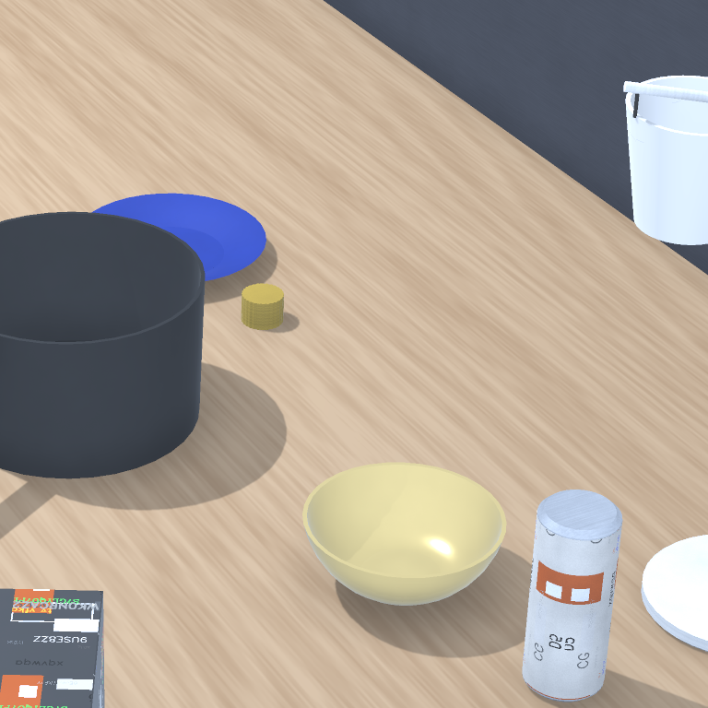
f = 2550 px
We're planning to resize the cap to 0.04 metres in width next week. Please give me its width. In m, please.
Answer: 0.03 metres
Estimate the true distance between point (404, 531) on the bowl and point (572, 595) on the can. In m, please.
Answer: 0.22 metres
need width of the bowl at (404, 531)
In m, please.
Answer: 0.13 metres
